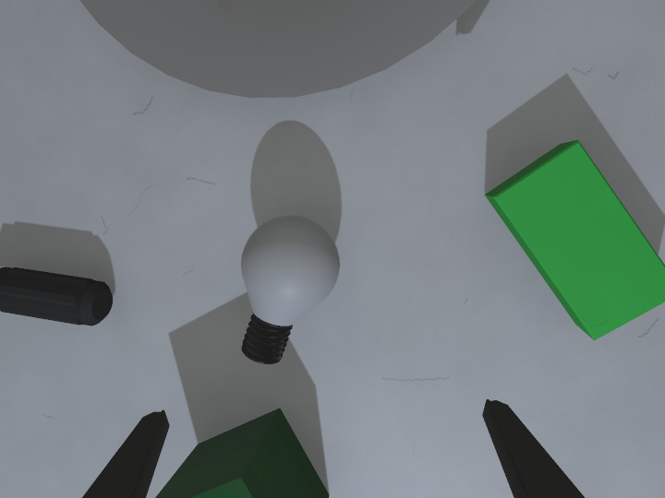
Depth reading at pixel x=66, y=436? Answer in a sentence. Pixel x=66, y=436 has a depth from the camera of 8.6 inches.
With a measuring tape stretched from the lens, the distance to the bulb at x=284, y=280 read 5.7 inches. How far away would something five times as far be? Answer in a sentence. Going by the figure you gave, it's 28.5 inches.
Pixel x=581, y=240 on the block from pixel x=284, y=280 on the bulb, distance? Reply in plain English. Straight-line distance, pixel x=581, y=240 on the block to pixel x=284, y=280 on the bulb: 3.9 inches.
